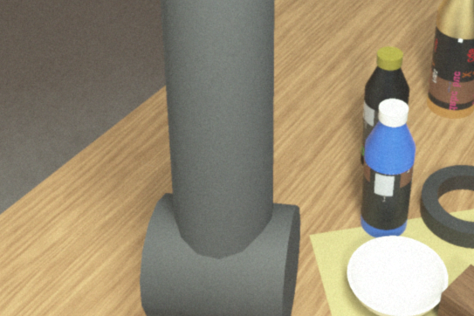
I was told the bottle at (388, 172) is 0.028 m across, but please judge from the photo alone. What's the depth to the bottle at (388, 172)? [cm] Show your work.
Physical span: about 5.1 cm
Endpoints: (364, 167), (412, 170)
Span in pixels = sqrt((412 - 364)^2 + (170 - 167)^2) = 48 px
Focal length: about 730 px
Depth = focal length * physical span / span in pixels = 730 * 5.1 / 48 = 77.6 cm
